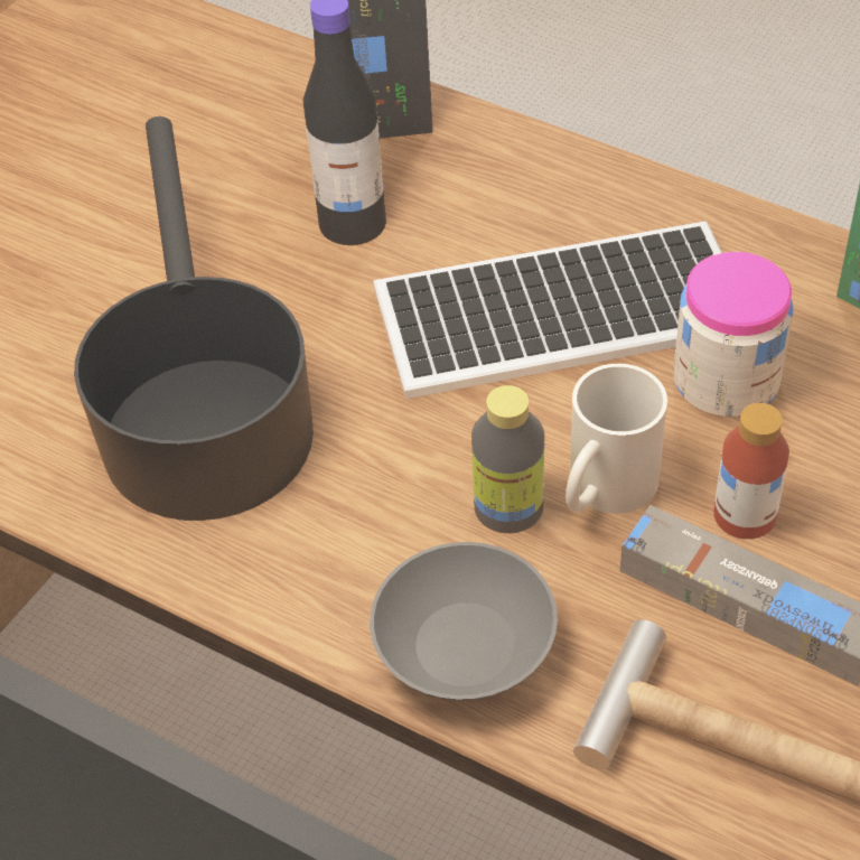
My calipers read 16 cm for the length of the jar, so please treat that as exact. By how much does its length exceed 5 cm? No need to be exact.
Going by the figure you gave, it's 11 cm.

